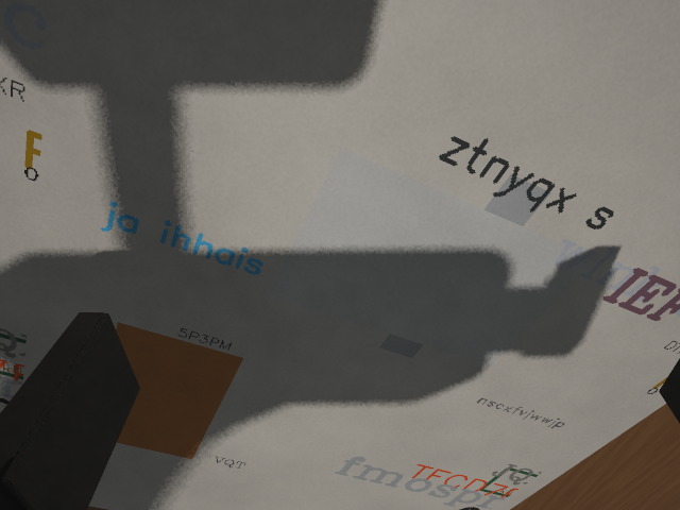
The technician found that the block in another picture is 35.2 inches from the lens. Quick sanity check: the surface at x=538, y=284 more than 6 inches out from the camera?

no

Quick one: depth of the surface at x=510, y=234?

4.1 inches

